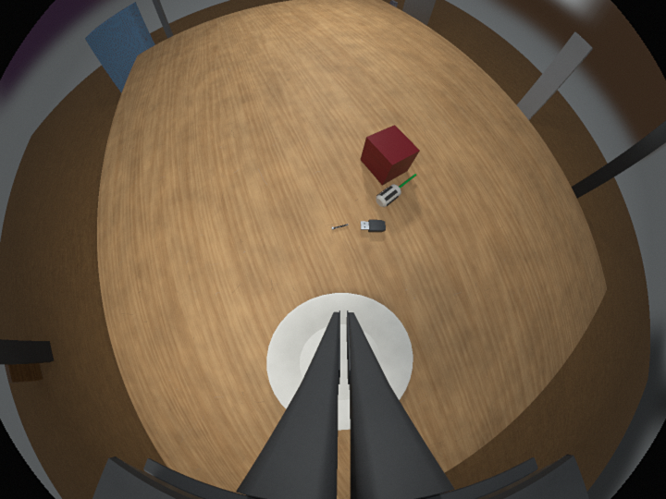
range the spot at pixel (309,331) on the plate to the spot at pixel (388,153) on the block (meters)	0.268
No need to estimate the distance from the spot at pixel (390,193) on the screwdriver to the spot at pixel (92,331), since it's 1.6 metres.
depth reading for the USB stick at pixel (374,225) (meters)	0.326
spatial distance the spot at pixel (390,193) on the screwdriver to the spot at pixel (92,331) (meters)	1.6
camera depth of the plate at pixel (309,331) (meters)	0.289
